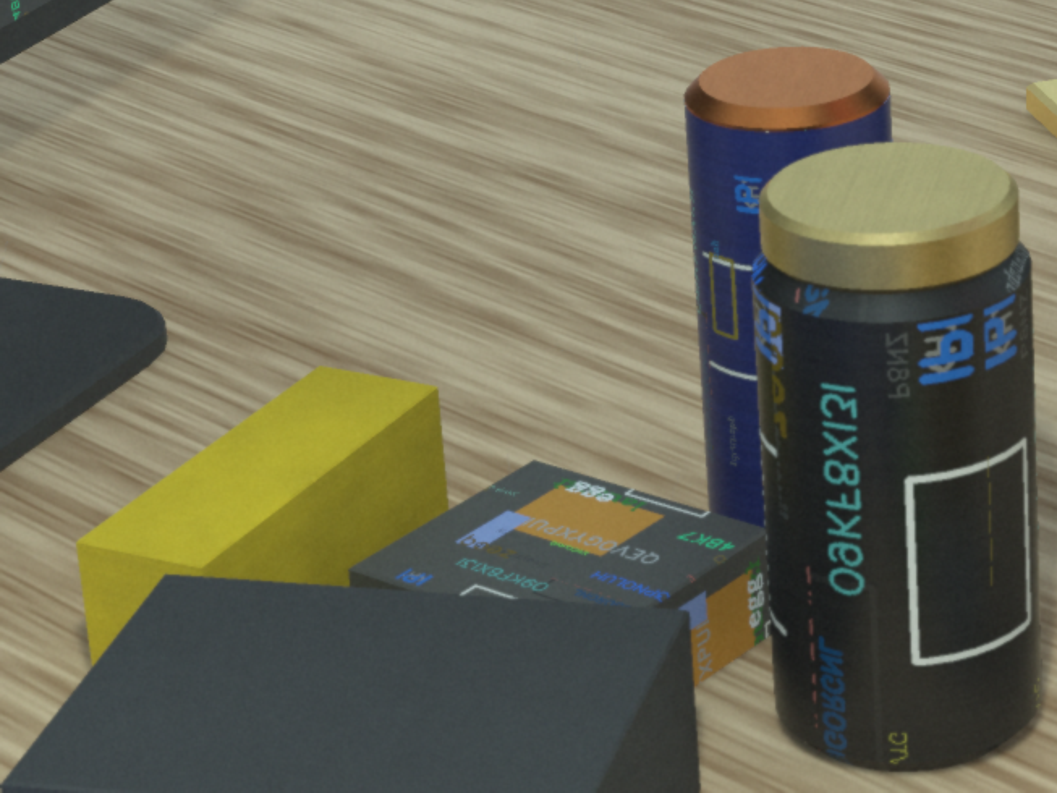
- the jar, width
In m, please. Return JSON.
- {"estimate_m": 0.065}
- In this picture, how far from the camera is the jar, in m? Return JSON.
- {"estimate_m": 0.922}
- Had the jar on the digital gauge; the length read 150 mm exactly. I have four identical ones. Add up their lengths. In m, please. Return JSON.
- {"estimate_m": 0.6}
